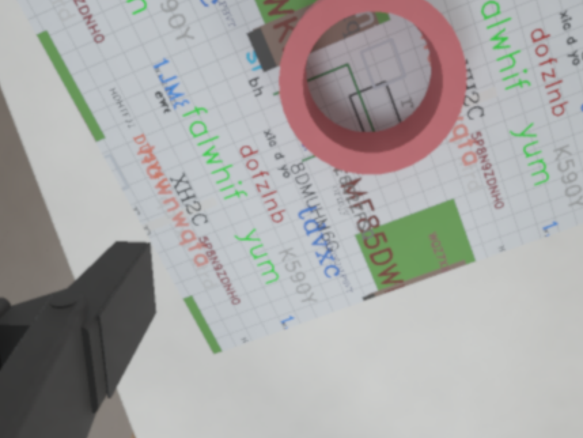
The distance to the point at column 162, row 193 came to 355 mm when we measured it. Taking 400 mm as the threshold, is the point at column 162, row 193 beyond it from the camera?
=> No
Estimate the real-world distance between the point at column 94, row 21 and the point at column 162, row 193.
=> Roughly 91 mm
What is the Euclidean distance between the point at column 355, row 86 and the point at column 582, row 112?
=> Roughly 117 mm
